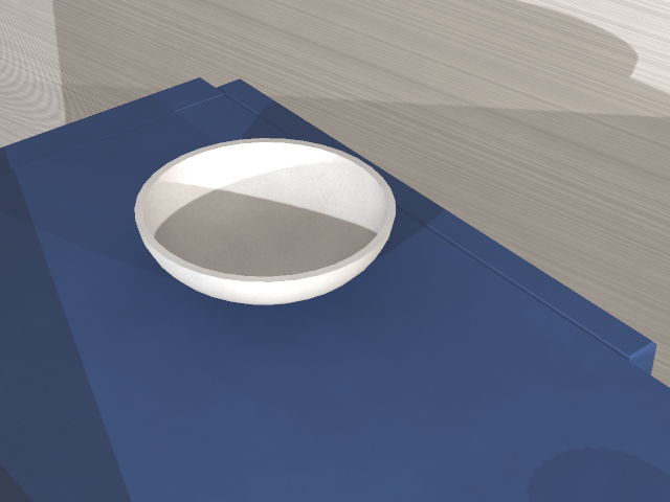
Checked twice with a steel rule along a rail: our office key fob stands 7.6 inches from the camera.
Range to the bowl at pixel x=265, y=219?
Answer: 20 inches
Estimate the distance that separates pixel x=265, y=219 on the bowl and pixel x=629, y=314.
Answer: 15.2 inches
